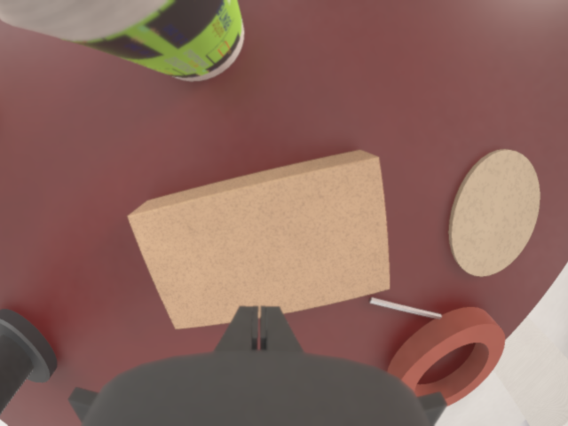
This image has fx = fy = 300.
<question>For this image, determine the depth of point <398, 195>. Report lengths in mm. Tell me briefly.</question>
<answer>The camera is separated from point <398, 195> by 173mm.</answer>
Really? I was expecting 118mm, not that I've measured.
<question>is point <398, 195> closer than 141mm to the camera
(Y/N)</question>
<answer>N.</answer>
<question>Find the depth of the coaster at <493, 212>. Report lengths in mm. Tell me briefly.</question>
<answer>Along the camera's viewing axis, the coaster at <493, 212> is 177mm out.</answer>
